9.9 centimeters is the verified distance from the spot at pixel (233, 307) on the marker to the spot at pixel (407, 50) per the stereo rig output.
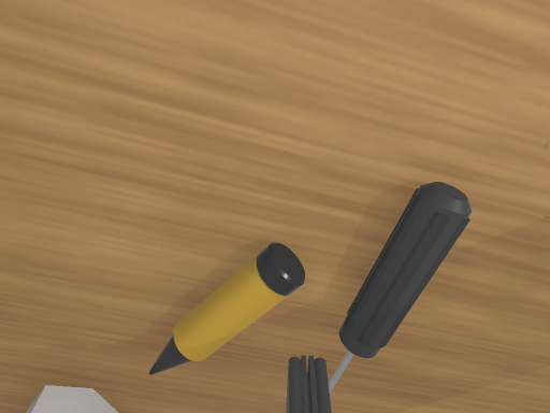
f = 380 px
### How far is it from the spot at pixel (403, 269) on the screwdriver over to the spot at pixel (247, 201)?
I get 5.7 centimeters.

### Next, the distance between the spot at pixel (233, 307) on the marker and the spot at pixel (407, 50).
Straight line: 9.9 centimeters.

